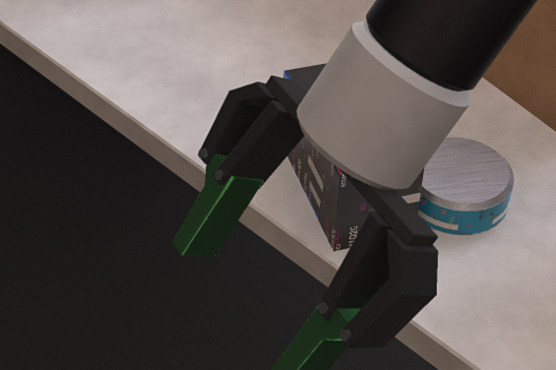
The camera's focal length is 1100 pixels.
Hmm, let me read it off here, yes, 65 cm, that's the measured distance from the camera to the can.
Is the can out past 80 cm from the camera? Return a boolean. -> false
